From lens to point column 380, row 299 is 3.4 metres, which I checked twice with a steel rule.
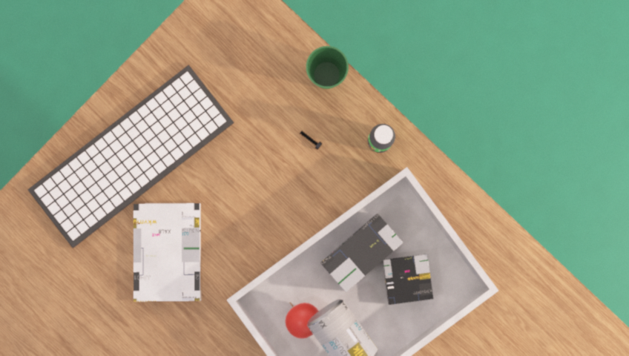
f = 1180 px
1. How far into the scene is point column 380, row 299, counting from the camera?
3.4 metres
